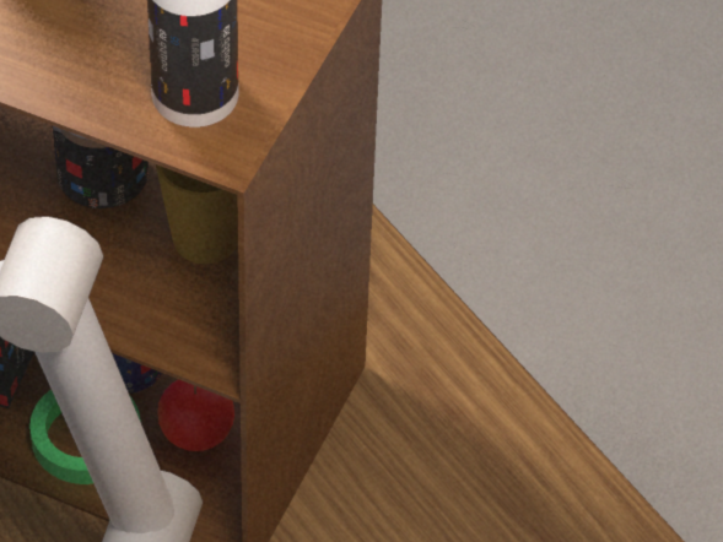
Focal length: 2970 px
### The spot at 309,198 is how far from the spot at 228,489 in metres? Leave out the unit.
0.43

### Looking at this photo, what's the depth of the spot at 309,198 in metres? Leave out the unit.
2.47

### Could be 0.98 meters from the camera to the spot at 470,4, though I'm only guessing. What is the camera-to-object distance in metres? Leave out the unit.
4.29

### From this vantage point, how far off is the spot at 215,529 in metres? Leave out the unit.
2.78

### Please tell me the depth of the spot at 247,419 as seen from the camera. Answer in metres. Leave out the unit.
2.54

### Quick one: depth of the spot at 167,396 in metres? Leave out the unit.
2.8

